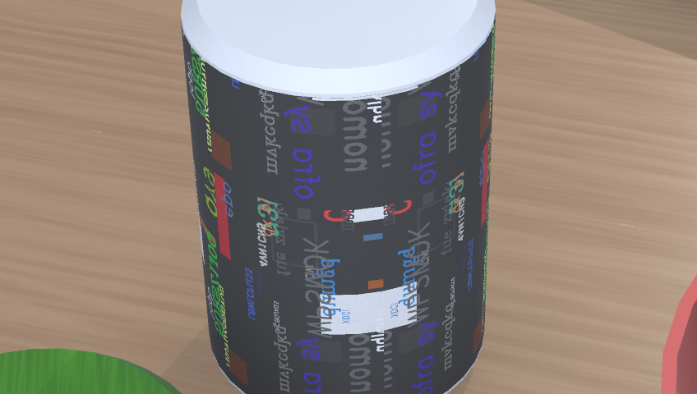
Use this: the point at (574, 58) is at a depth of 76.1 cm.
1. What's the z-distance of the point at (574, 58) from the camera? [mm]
761 millimetres.
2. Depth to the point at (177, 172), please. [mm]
Approximately 703 millimetres.
